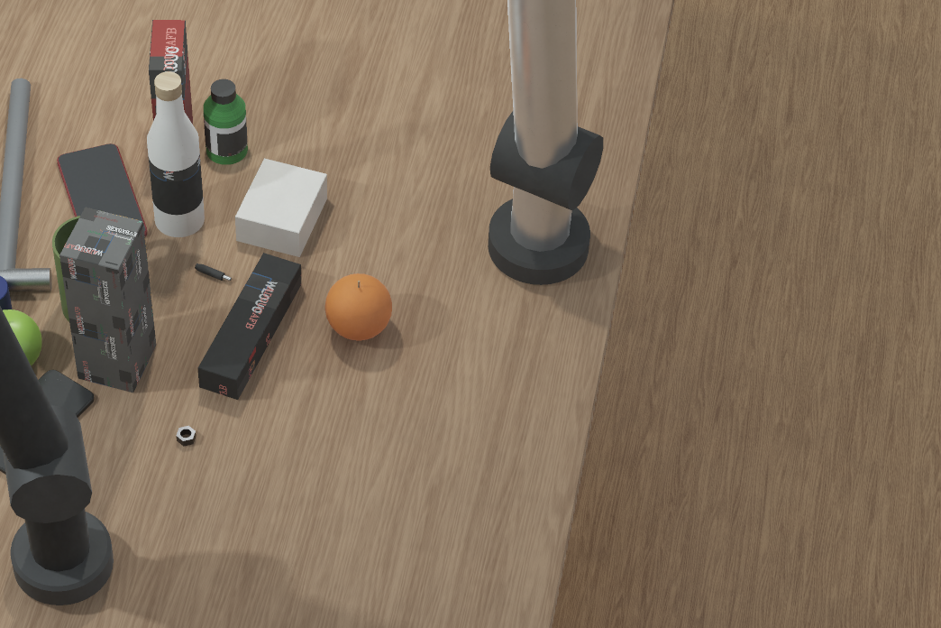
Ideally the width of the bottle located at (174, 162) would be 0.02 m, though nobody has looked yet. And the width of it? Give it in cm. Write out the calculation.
Distance from the camera ≈ 266.6 cm
Opposite edges: (149, 156), (199, 152)
Size in pixels = √((199 - 149)² + (156 - 152)²) = 50 px
Focal length ≈ 2310 px
Physical size = distance from the camera × size in pixels / focal length = 266.6 × 50 / 2310 = 5.8 cm
